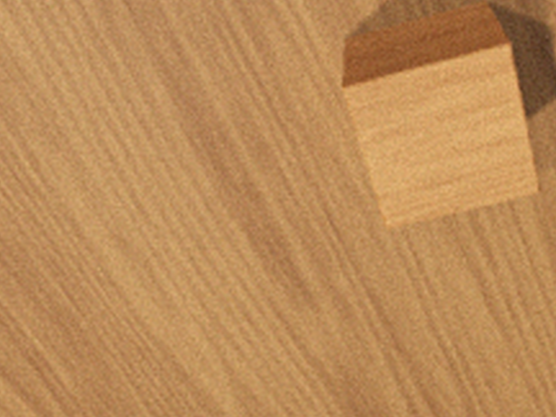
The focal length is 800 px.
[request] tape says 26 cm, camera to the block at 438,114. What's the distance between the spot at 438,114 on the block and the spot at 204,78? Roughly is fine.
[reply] about 10 cm
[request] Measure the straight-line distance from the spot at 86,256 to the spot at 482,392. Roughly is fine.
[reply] about 20 cm
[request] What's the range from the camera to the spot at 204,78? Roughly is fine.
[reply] about 32 cm
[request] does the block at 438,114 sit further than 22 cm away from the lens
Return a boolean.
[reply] true
